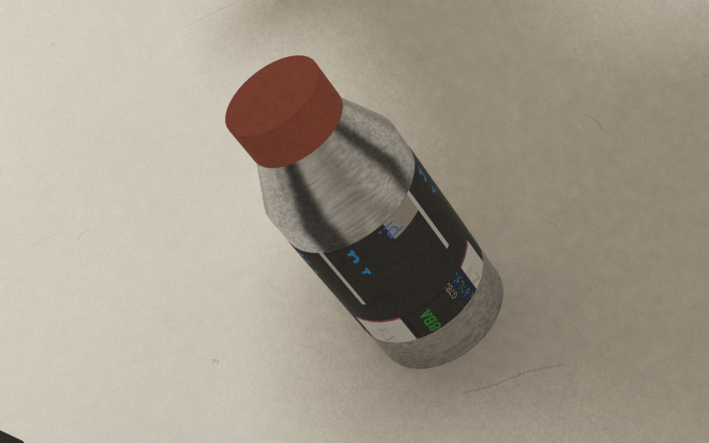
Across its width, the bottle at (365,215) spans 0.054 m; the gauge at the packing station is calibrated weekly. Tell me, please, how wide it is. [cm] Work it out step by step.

Real size ≈ 5.4 cm (from the question)
So the width is 5.4 cm.
